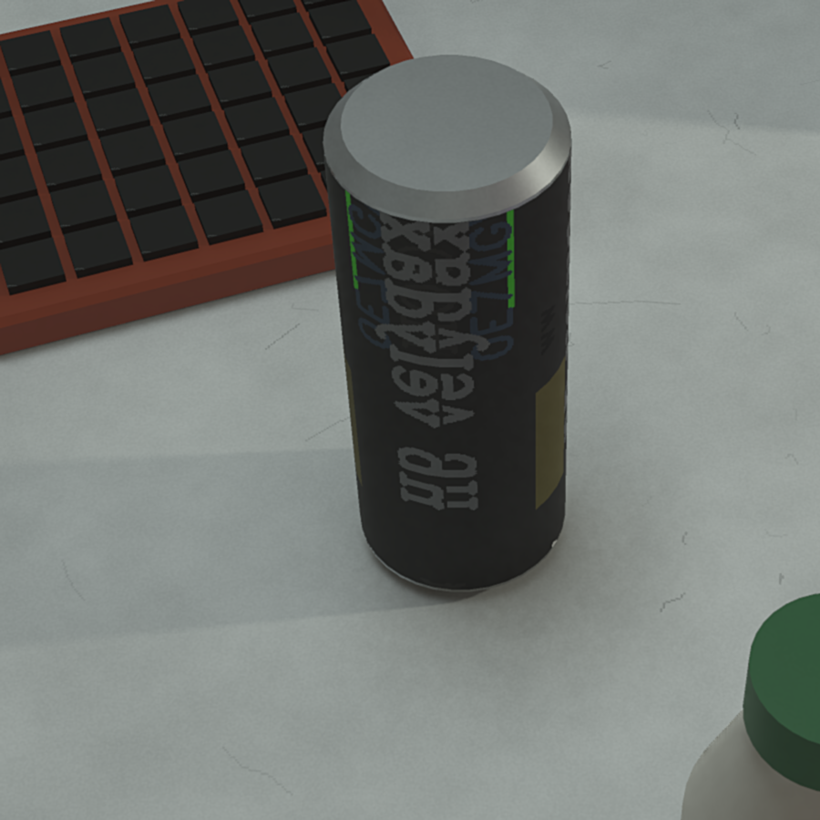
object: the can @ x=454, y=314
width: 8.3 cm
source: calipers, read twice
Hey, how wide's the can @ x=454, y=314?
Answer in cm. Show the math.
Physical span ≈ 8.3 cm, as given
So the width is 8.3 cm.
